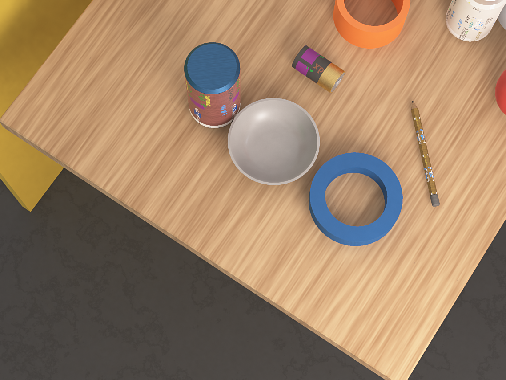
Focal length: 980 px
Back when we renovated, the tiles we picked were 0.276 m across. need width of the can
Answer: The true width of the can is 0.064 m.
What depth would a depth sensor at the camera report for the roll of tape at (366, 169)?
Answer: The range from the camera to the roll of tape at (366, 169) is 1.211 m.
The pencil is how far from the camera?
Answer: Relative to the camera, the pencil sits at a depth of 1.23 m.
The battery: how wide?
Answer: The width of the battery is 0.032 m.
